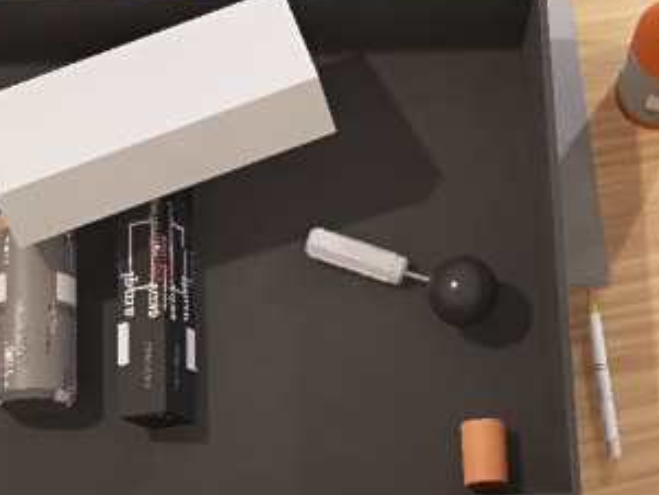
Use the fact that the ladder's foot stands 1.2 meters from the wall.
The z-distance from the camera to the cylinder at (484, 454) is 1.6 meters.
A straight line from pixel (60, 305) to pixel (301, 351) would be 0.2 meters long.
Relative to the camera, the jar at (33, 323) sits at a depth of 1.6 meters.
